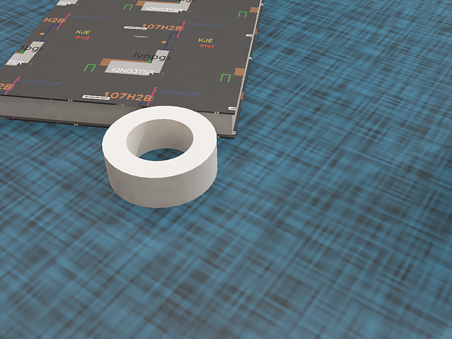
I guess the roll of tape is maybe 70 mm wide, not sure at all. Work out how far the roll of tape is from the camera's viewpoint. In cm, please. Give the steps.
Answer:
True size ≈ 5.2 cm
Edge pixels: (104, 156), (216, 156)
Size in pixels = 216 − 104 = 112 px
Focal length ≈ 540 px
Depth = focal length × true size / size in pixels = 540 × 5.2 / 112 = 25.1 cm
